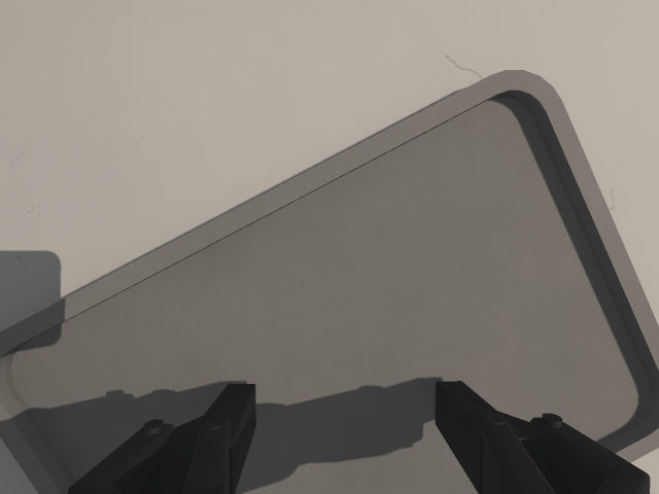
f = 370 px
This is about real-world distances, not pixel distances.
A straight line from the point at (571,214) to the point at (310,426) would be 11.9 centimeters long.
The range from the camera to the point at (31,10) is 11.7 centimeters.
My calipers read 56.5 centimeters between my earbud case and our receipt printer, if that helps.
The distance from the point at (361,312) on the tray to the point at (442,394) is 3.7 centimeters.
